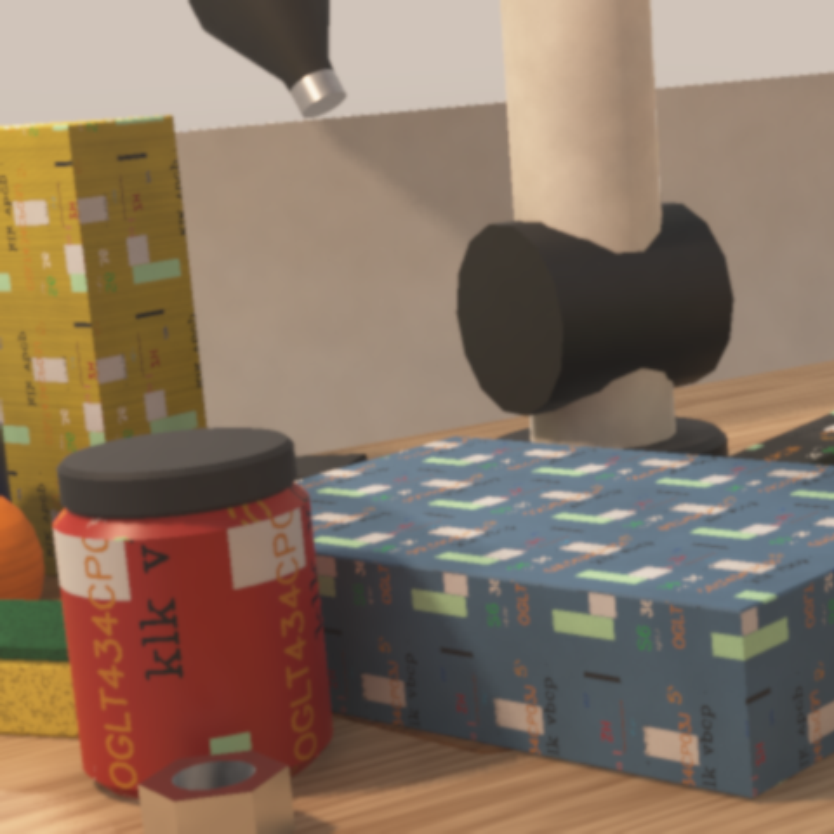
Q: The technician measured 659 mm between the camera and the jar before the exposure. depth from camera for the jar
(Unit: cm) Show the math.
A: Distance from the camera ≈ 65.9 cm (your figure)
No estimate is needed, so the answer is 65.9 cm.
